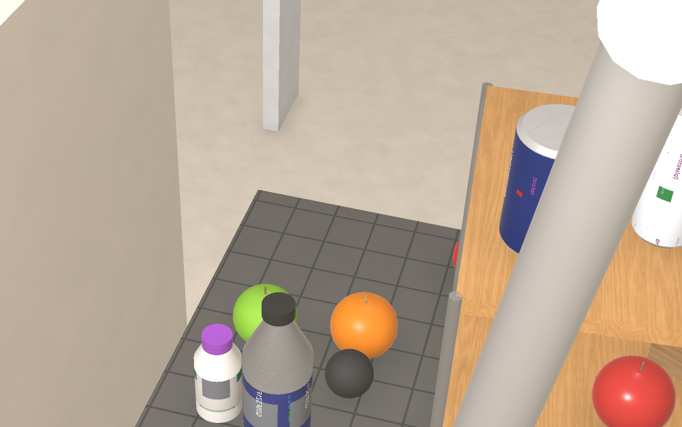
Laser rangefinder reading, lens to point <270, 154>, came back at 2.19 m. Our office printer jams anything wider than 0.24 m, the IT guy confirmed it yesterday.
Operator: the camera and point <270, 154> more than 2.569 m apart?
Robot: Nope.
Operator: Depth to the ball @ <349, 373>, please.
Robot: Roughly 0.933 m.
